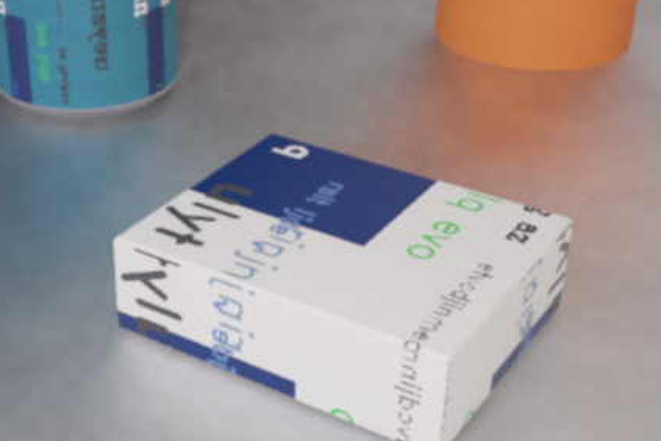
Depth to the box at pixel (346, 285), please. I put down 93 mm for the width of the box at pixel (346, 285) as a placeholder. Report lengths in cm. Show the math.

Physical span ≈ 9.2 cm
Edge pixels: (172, 202), (525, 347)
Span in pixels = sqrt((525 - 172)^2 + (347 - 202)^2) = 382 px
Focal length ≈ 1220 px
Distance = focal length * physical span / span in pixels = 1220 * 9.2 / 382 = 29.4 cm
